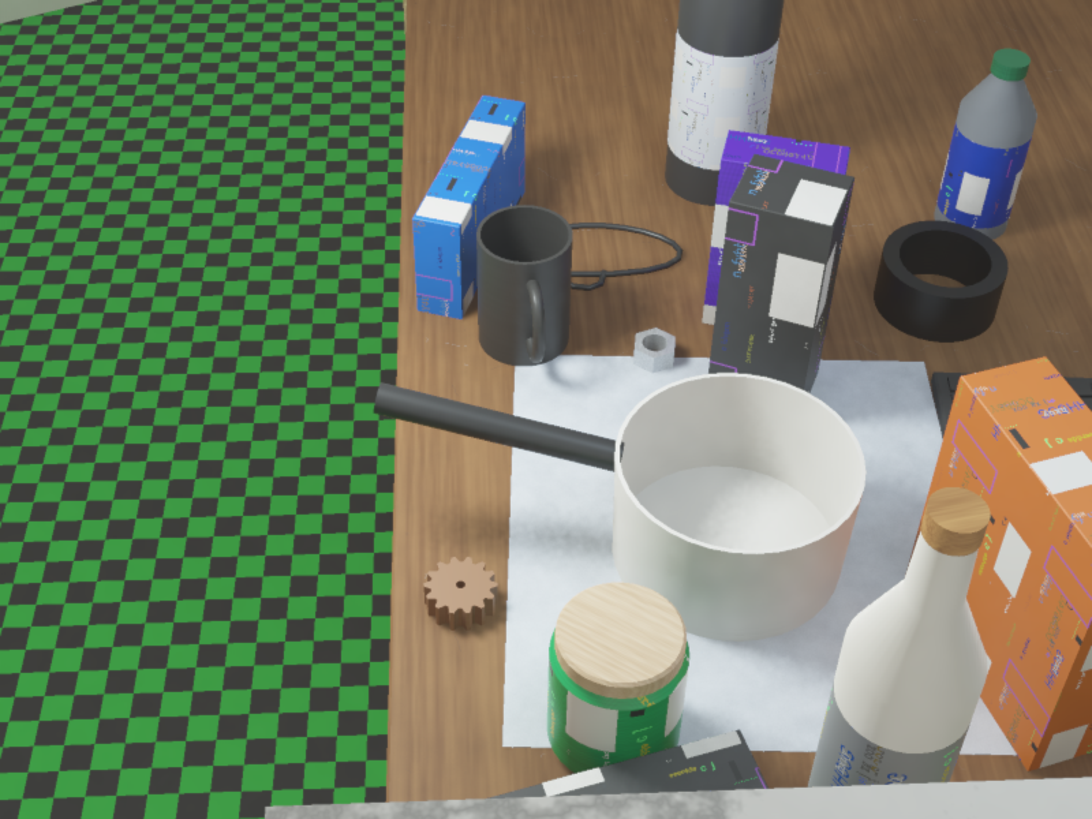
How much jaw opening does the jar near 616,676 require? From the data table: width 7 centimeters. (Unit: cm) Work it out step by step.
Real span: about 7.0 cm (from the question)
Answer: 7.0 cm
